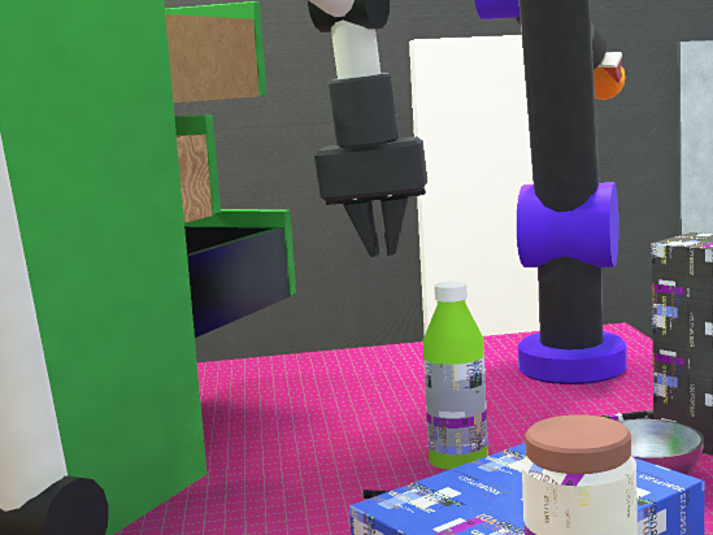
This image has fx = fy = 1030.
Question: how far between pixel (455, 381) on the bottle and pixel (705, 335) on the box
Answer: roughly 0.232 metres

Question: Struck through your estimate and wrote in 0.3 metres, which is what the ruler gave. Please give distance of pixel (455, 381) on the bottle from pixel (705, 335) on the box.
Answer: It comes to 0.3 metres.

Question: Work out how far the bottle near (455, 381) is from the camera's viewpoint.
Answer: 1.206 metres from the camera.

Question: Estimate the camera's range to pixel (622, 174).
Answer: 4.429 metres from the camera.

